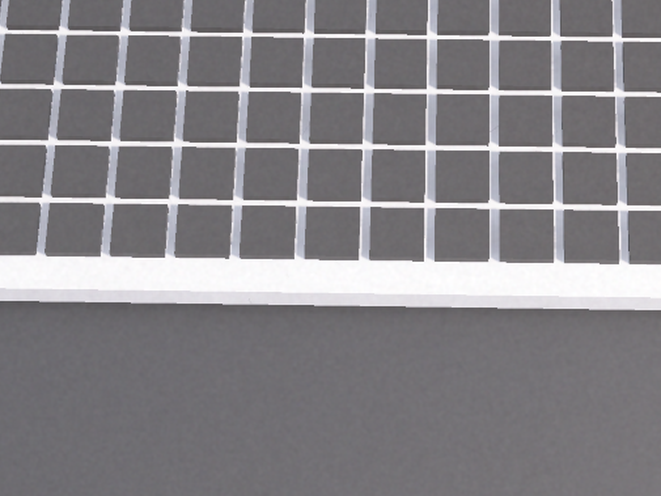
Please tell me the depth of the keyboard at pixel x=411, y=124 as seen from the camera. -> It's 567 millimetres away.
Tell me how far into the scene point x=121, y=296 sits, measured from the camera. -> It's 560 millimetres away.
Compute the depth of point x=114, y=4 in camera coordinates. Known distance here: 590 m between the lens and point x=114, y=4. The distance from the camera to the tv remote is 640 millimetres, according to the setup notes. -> 590 m can't be right. It looks like about 588 millimetres.
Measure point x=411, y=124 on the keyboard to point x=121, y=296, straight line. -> Estimated: 101 millimetres.
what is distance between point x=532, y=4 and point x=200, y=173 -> The distance is about 115 millimetres.
